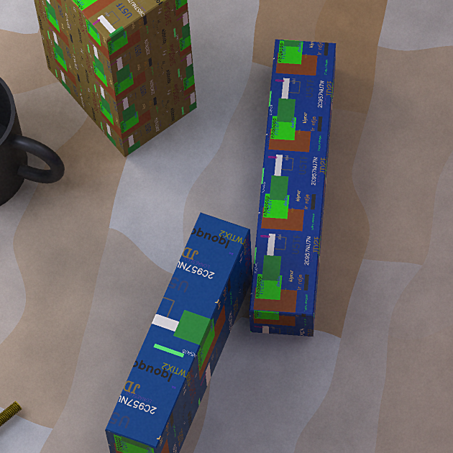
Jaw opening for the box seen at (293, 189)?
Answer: 0.05 m
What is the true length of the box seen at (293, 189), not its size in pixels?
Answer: 0.22 m
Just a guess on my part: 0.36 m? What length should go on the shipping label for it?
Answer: 0.22 m
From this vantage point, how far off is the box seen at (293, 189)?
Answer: 1.63 m
